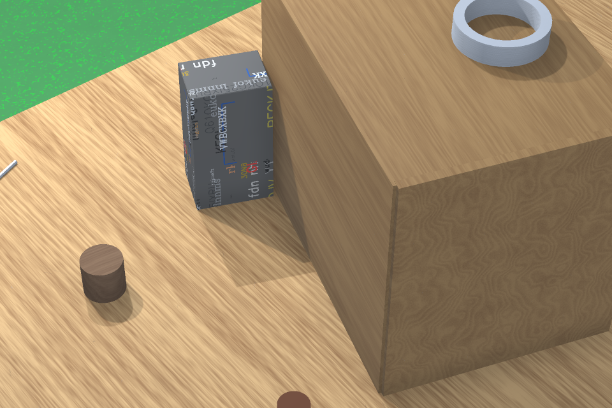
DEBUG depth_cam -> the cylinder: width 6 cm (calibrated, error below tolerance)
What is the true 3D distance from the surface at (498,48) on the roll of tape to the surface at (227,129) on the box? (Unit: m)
I get 0.46 m.
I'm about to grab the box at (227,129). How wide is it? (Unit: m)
0.14 m wide.
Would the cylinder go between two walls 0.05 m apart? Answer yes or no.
No.
